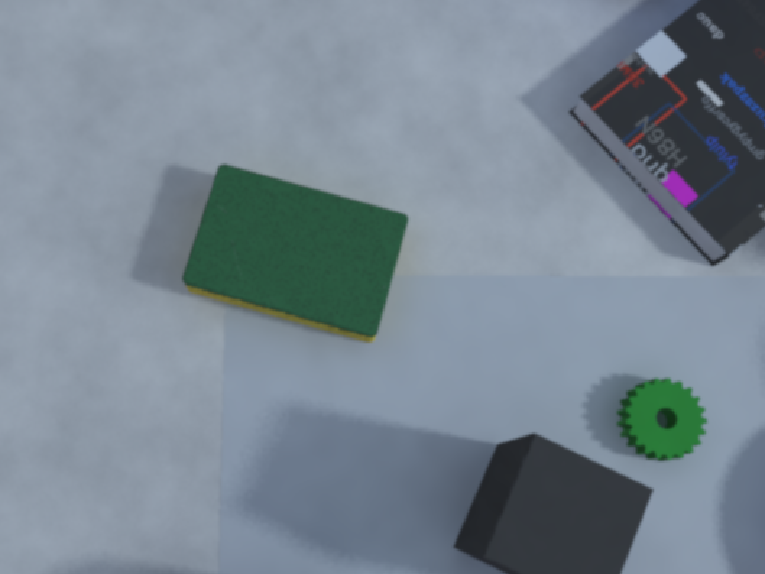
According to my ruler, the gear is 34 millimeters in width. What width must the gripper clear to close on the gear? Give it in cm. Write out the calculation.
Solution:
Actual size: about 3.4 cm (your figure)
No estimate is needed, so the answer is 3.4 cm.
